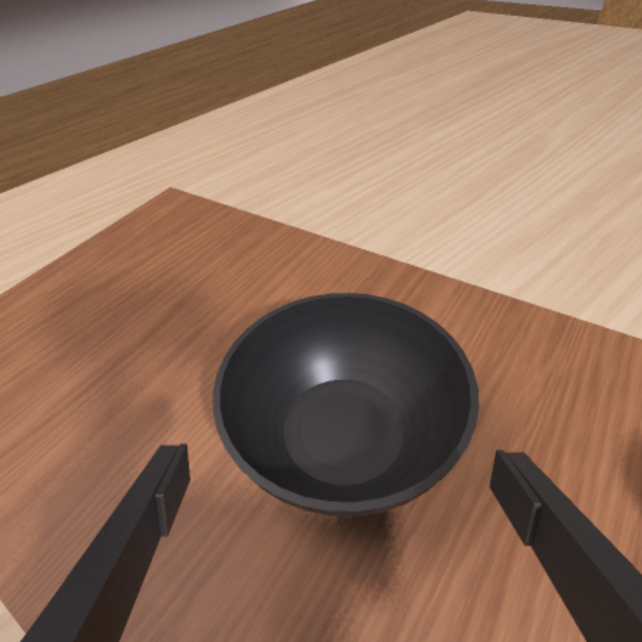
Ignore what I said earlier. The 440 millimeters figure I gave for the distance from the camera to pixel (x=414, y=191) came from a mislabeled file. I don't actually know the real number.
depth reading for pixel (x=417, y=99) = 488 millimeters
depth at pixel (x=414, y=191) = 354 millimeters
